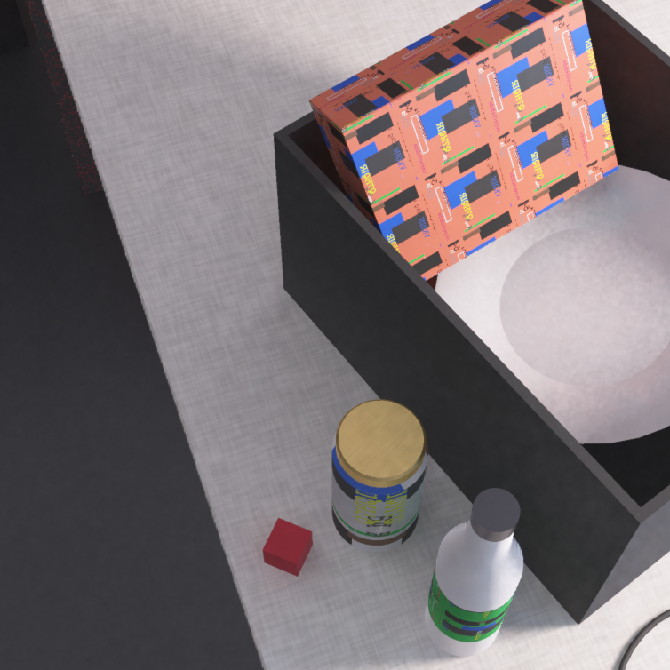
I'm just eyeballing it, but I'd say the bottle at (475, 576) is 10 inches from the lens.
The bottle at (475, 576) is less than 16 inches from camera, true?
no
